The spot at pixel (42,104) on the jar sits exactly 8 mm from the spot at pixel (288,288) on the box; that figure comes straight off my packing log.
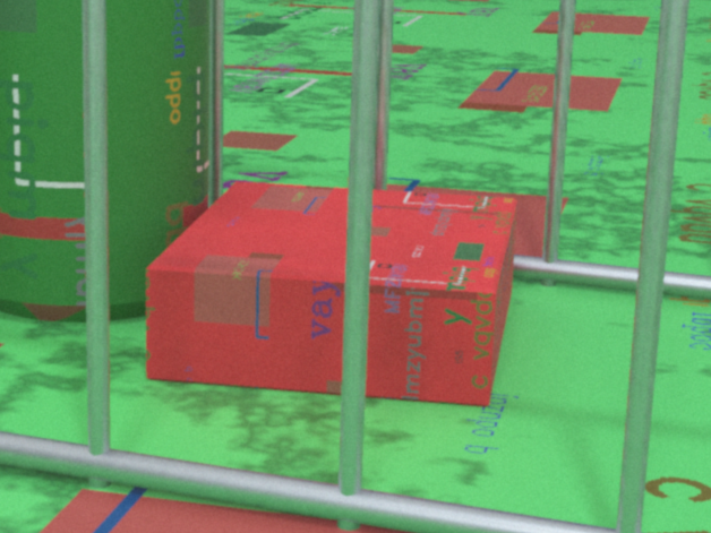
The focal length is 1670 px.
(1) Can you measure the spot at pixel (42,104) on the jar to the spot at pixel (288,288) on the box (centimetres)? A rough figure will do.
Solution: That 8 mm doesn't fit this picture. I'd estimate 8 cm.
